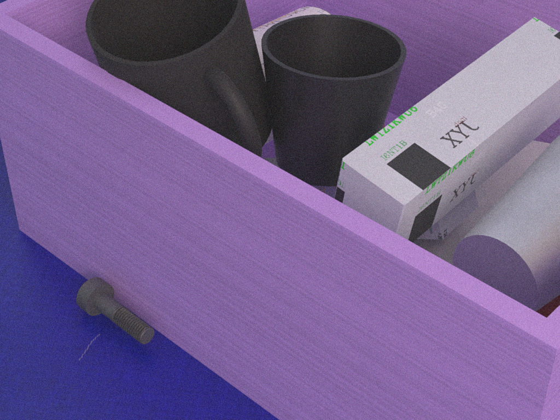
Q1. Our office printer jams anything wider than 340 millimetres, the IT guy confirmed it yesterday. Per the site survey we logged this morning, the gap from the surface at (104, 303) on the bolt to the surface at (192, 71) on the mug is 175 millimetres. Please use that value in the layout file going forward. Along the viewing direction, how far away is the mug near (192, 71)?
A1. 563 millimetres.

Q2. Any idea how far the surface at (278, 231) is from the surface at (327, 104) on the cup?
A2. 93 millimetres.

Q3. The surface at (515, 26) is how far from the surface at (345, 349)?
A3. 302 millimetres.

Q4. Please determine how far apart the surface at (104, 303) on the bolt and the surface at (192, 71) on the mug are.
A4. 175 millimetres.

